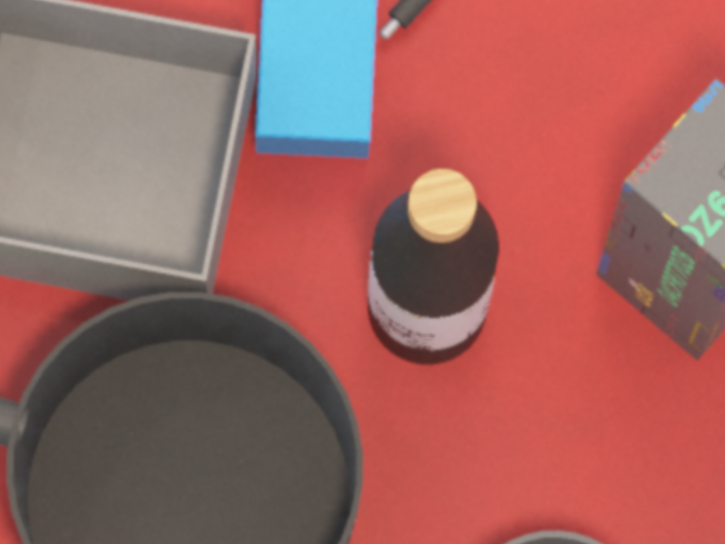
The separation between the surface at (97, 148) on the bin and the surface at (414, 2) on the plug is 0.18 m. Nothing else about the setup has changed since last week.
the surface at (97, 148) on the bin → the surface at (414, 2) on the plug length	0.18 m
